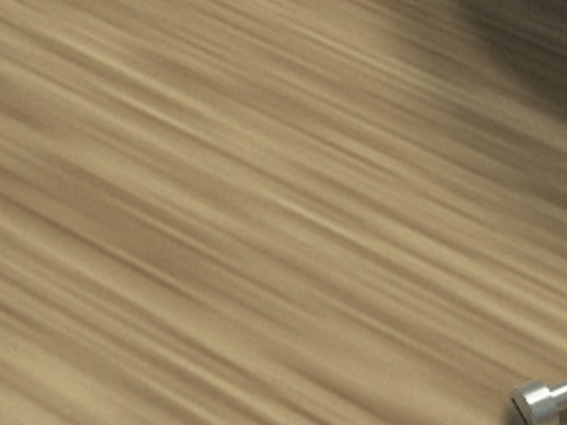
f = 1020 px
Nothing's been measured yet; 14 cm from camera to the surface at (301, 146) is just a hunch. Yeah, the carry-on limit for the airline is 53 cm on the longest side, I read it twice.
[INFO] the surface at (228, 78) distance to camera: 18 cm
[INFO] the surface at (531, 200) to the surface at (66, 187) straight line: 8 cm
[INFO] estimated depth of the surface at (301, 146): 18 cm
